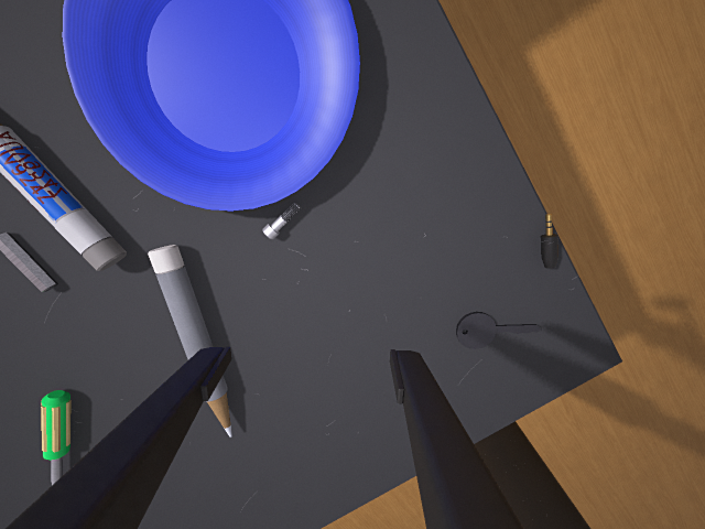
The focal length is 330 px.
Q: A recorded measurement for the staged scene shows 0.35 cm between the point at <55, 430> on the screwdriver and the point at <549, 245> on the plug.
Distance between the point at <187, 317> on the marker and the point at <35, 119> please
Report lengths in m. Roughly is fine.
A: 0.14 m
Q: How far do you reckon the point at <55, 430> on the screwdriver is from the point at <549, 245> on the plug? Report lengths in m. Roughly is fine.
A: 0.35 cm can't be right. It looks like about 0.35 m.
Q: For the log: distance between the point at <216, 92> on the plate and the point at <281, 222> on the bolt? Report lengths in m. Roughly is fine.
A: 0.08 m
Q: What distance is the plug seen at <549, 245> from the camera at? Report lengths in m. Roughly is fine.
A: 0.21 m
